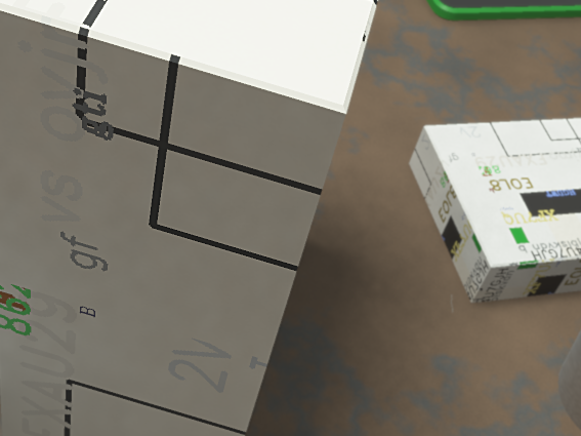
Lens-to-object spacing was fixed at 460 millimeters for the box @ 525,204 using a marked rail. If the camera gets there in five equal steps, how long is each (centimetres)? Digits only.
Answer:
9.2
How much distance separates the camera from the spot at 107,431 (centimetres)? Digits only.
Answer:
26.6
